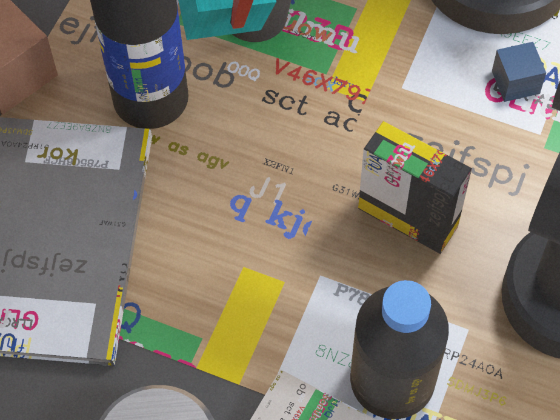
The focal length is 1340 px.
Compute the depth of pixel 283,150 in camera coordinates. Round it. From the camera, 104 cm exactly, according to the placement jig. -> 104 cm
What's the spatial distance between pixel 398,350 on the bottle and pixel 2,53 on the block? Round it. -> ~39 cm
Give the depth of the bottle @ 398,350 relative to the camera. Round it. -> ~85 cm
